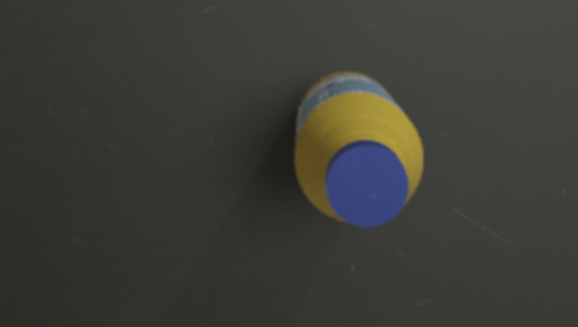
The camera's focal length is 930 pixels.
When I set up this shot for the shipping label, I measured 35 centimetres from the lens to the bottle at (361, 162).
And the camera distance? It's 35 centimetres away.
